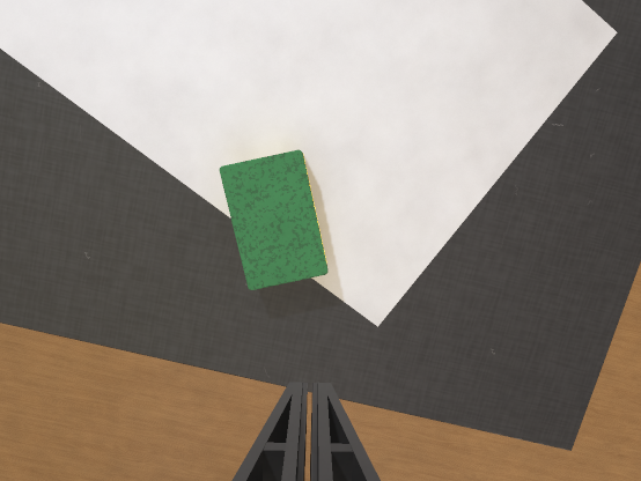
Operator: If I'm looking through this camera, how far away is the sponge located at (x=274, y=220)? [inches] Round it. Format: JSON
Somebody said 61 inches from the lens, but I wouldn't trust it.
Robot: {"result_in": 14}
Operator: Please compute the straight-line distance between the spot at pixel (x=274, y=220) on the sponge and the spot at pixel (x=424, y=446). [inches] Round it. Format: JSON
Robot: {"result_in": 55}
